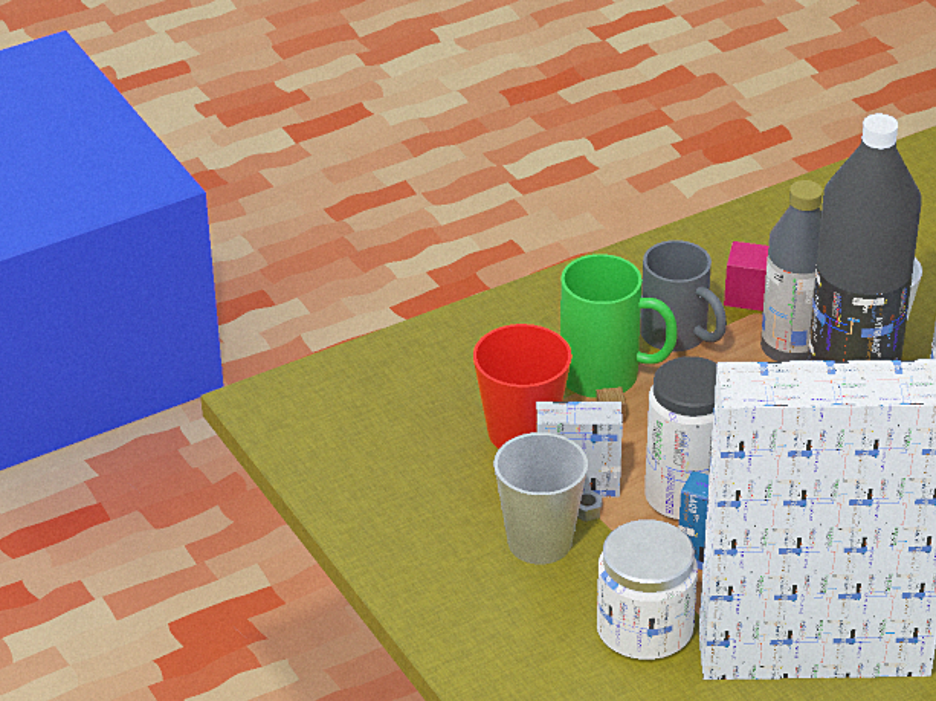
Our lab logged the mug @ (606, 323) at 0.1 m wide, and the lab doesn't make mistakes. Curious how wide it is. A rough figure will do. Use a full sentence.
The physical width of the mug @ (606, 323) comes out to 0.1 m.

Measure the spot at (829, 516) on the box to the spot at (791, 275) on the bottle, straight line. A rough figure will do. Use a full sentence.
As the crow flies, the spot at (829, 516) on the box to the spot at (791, 275) on the bottle is 0.4 m.

